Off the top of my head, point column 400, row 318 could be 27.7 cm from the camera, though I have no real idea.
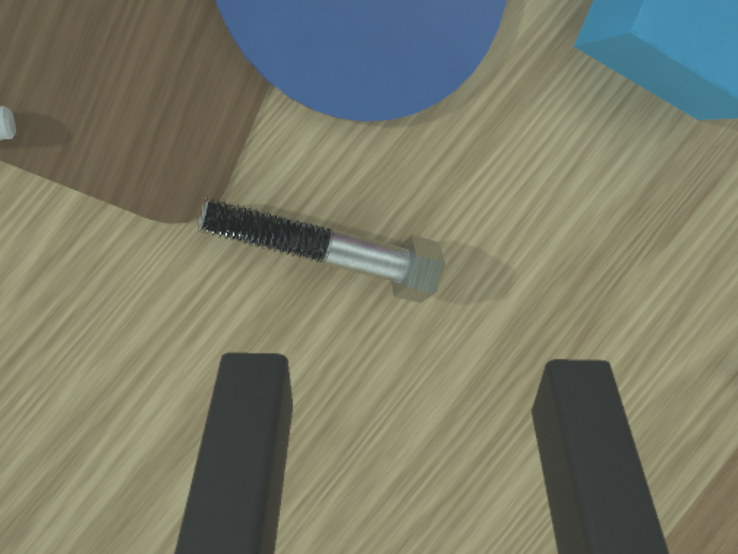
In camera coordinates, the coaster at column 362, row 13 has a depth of 20.7 cm.
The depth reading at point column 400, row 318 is 23.5 cm.
